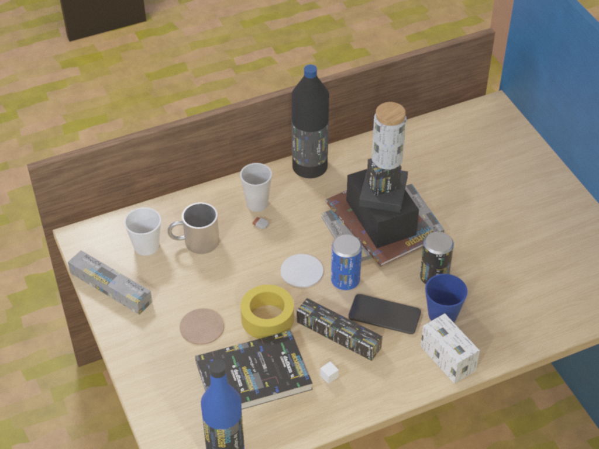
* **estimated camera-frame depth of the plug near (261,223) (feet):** 9
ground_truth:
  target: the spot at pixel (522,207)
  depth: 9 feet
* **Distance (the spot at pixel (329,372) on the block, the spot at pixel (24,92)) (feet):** 7
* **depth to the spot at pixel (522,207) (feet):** 9
